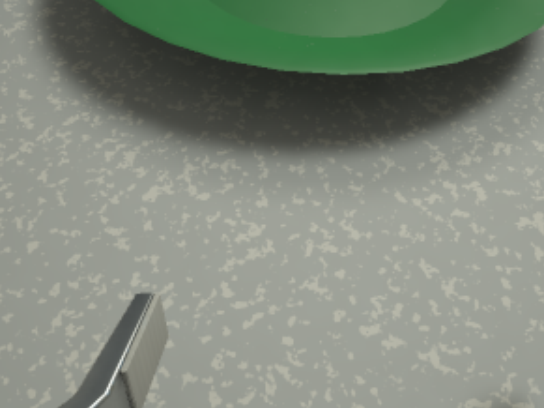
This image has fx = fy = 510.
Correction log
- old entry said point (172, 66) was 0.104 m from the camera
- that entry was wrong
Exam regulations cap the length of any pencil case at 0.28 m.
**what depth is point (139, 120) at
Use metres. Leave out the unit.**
0.181

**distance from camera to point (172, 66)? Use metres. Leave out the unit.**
0.198

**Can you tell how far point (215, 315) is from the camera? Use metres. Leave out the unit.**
0.136

